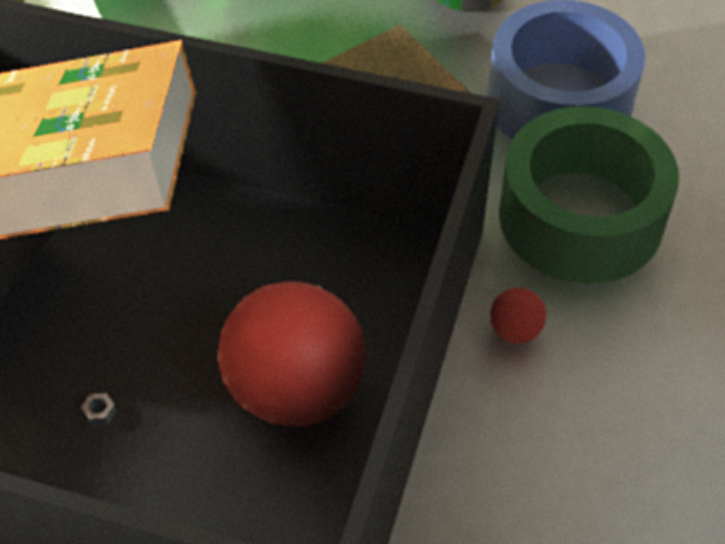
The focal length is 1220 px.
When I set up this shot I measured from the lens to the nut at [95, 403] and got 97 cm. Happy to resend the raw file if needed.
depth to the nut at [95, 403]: 97 cm
